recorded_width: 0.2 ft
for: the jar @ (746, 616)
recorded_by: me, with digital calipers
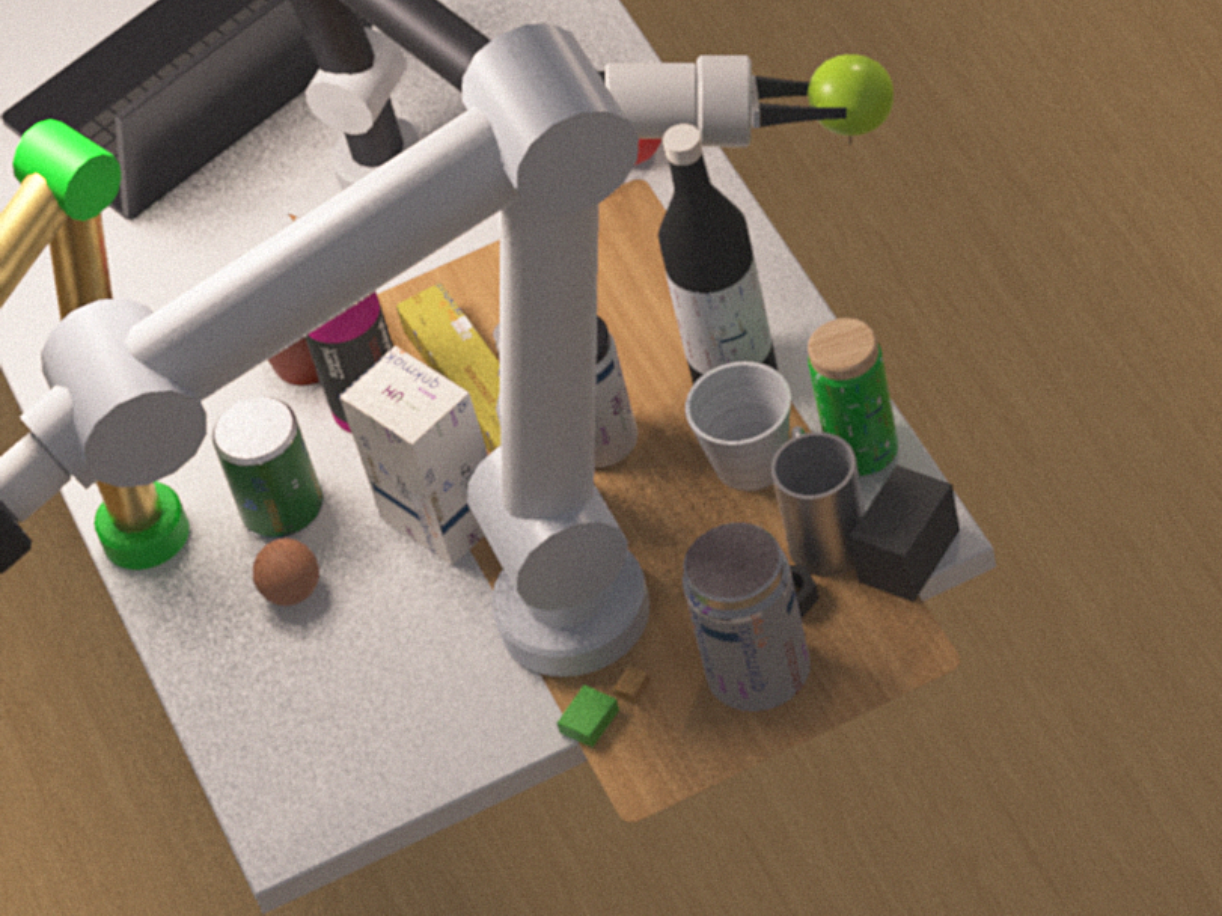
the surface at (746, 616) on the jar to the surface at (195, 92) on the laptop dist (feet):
2
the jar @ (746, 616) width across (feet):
0.2
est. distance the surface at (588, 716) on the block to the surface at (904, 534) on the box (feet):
0.7
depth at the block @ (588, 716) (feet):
8.3
